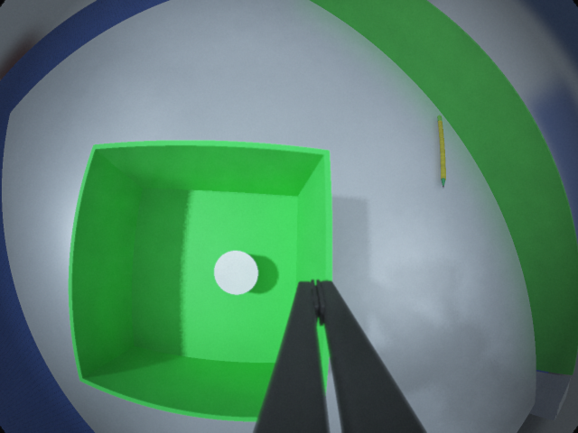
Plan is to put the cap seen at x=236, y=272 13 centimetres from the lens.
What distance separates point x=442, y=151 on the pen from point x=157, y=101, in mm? 349
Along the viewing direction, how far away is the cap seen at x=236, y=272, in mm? 146
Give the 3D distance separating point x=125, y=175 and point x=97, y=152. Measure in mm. 40
